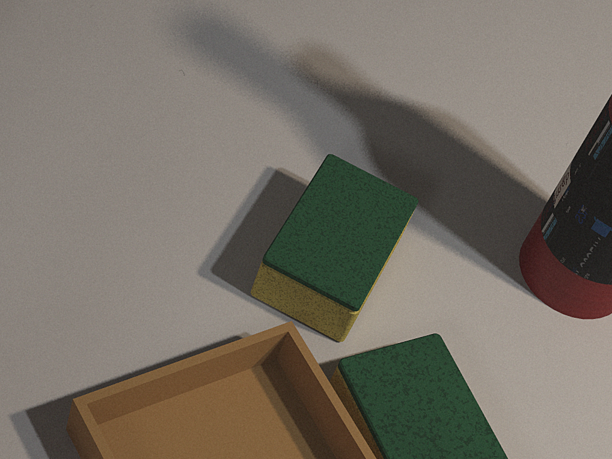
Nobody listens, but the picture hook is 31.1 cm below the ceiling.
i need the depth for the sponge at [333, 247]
89.4 cm
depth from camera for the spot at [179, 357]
87 cm
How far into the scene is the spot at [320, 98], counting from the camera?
102.2 cm
